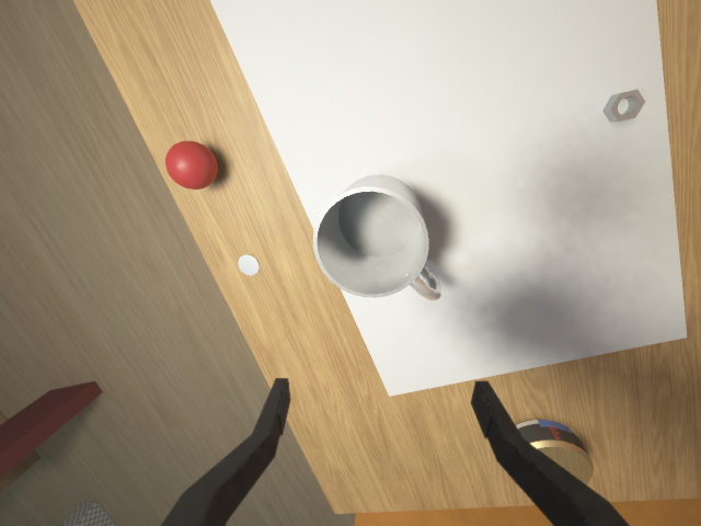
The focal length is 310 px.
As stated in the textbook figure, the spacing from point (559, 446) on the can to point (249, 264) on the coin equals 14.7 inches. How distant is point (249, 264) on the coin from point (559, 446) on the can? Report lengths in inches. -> 14.7
